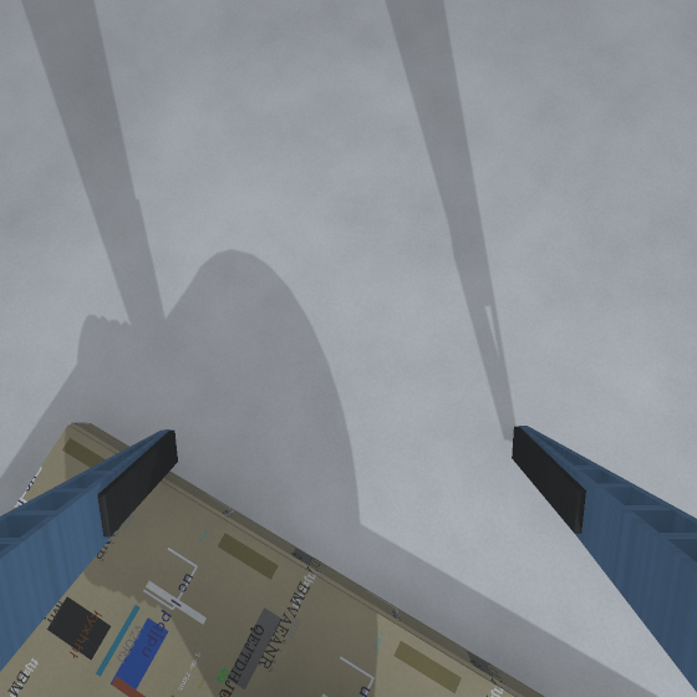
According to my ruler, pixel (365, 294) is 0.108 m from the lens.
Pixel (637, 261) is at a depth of 0.107 m.
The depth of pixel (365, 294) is 0.108 m.
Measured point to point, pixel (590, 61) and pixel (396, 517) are 0.142 m apart.
